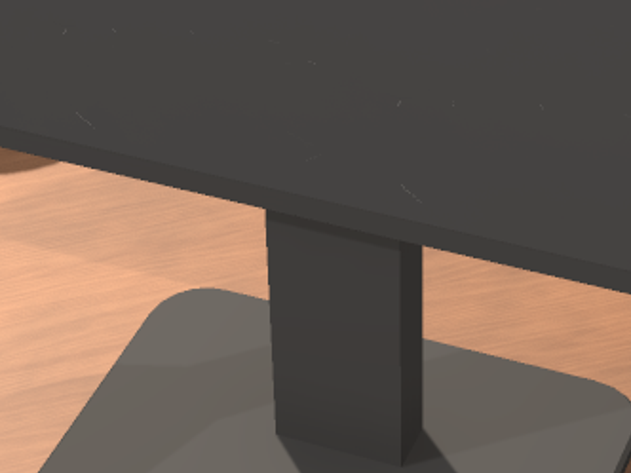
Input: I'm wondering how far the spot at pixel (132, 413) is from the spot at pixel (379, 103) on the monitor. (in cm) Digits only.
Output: 21.8
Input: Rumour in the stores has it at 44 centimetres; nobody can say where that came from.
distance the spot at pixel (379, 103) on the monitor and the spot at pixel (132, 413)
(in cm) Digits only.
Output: 21.8
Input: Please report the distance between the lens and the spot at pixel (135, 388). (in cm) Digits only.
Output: 107.5
